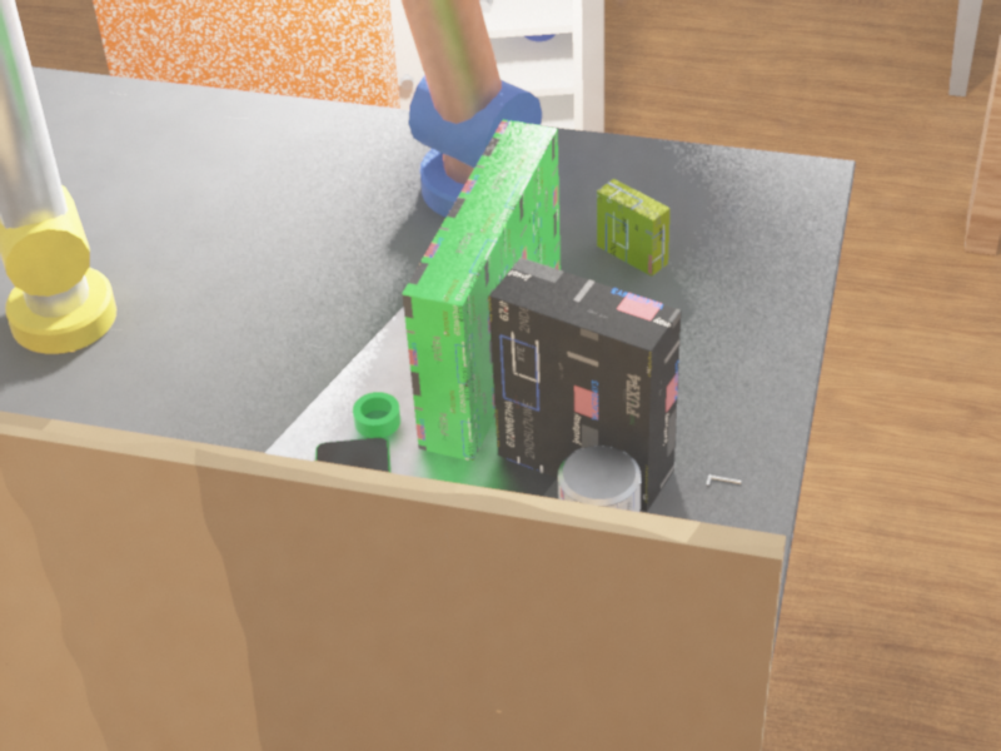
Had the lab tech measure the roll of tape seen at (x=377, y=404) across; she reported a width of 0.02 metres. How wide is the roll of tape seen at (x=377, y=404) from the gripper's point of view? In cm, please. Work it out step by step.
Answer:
Real span ≈ 2.0 cm (from the question)
No estimate is needed, so the answer is 2.0 cm.
